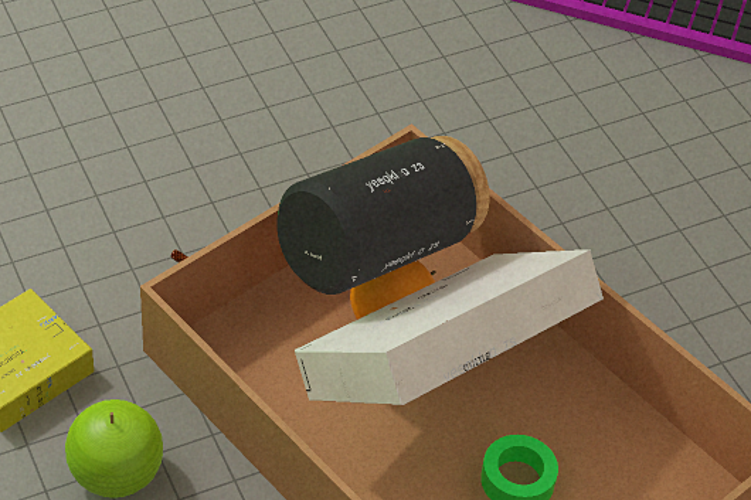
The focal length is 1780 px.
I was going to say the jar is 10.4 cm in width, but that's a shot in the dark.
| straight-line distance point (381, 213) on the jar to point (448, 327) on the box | 9.7 cm |
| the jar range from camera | 120.8 cm |
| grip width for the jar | 7.8 cm |
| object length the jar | 15.9 cm |
